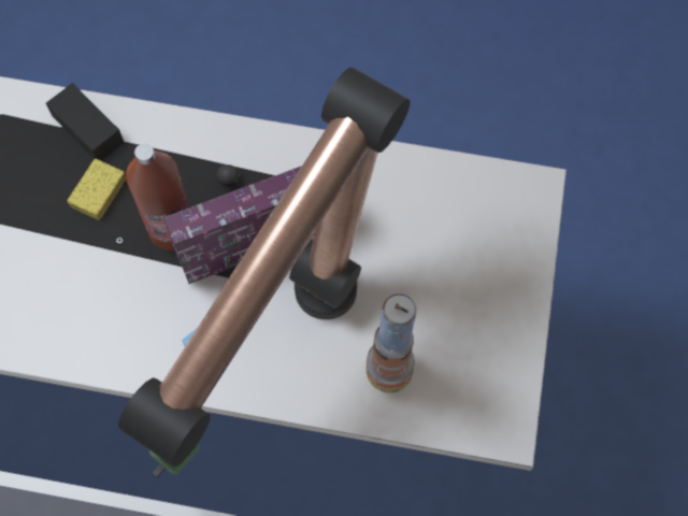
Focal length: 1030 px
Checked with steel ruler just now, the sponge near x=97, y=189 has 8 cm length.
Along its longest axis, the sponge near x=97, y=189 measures 8 cm.
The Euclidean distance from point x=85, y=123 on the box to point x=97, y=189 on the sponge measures 10 cm.
